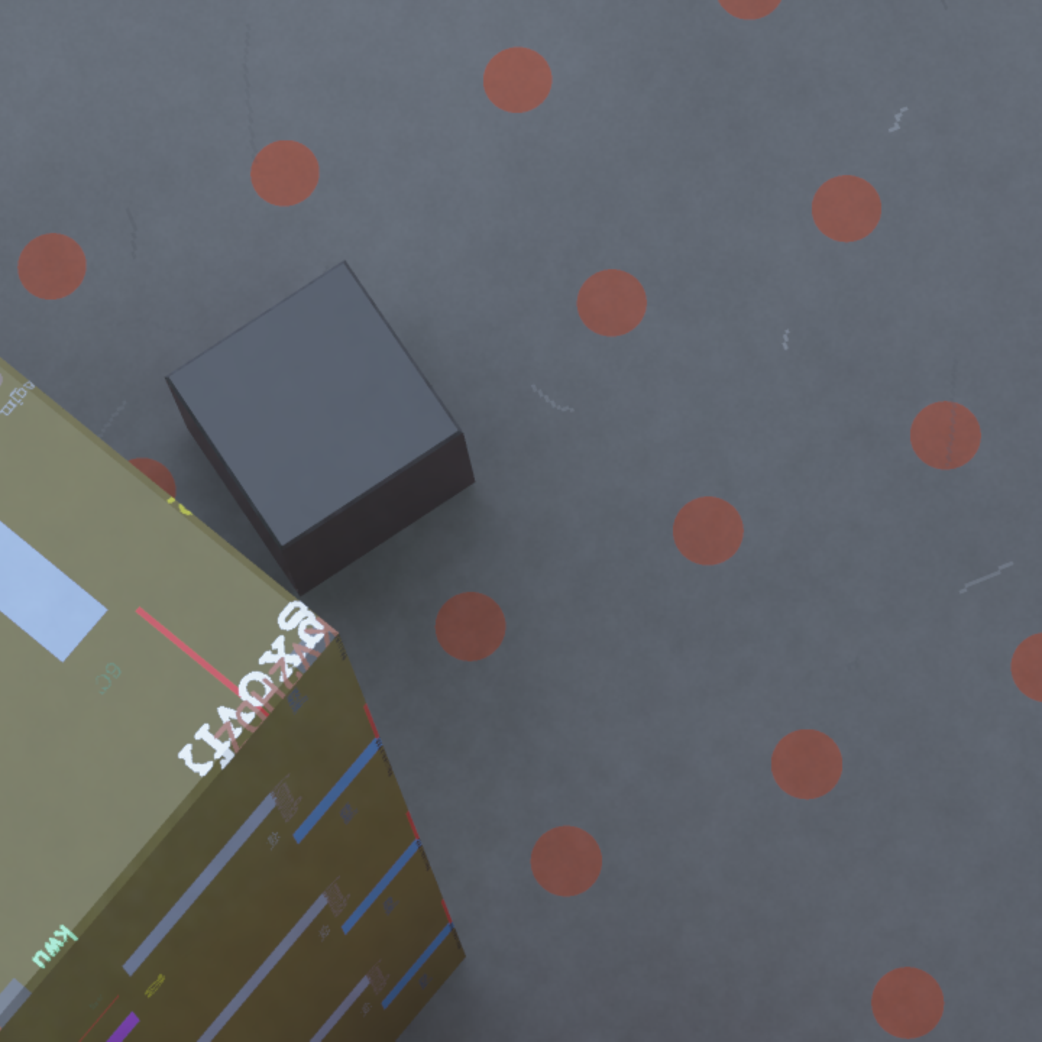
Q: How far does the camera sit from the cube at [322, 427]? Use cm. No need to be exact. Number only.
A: 69
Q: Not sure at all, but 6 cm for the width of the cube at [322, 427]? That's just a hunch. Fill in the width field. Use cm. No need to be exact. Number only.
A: 3
